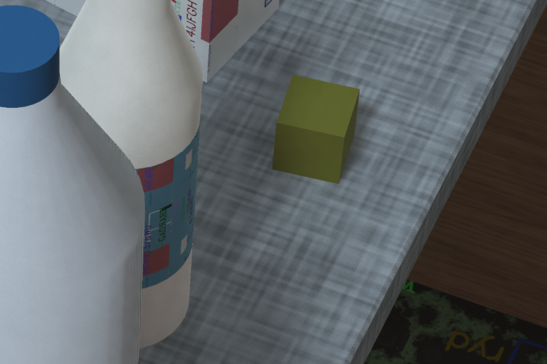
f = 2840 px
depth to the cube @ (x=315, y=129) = 1.251 metres
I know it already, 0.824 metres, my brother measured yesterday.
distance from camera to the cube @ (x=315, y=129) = 0.824 metres
